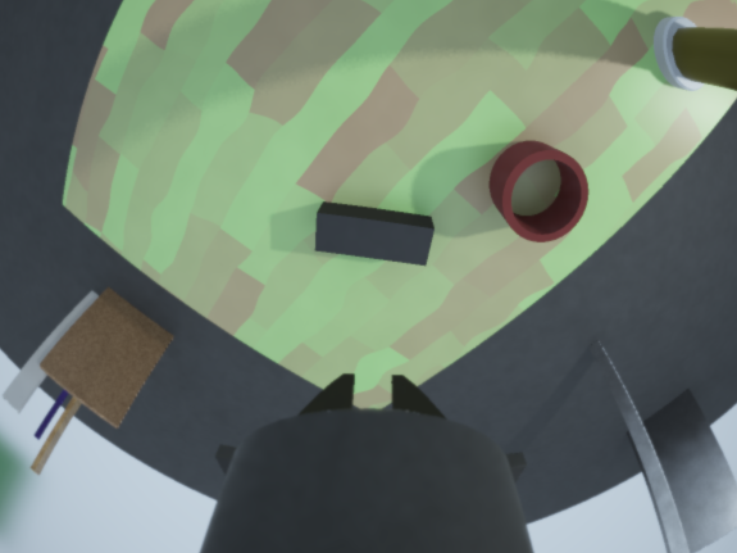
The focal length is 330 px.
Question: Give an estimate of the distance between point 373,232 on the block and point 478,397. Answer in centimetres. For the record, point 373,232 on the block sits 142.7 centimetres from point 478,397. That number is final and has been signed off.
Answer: 142.7 centimetres.

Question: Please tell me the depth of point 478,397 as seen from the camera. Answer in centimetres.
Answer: 146.6 centimetres.

